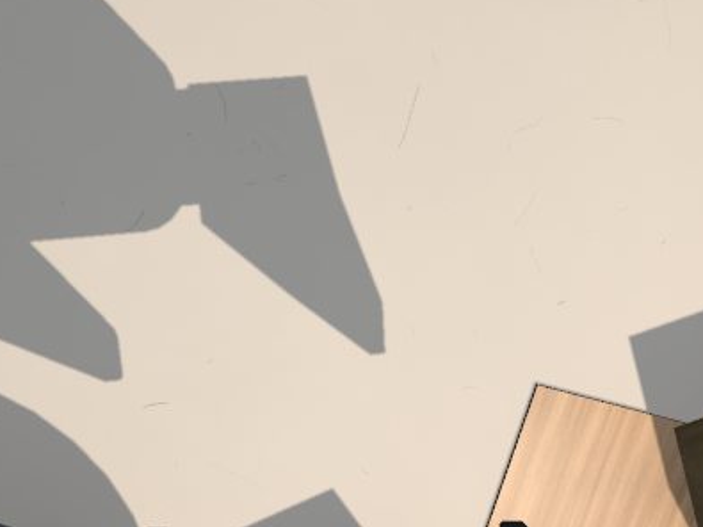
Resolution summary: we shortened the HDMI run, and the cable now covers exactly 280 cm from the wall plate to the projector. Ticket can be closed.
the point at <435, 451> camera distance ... 18 cm
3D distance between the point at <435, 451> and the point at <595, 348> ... 5 cm
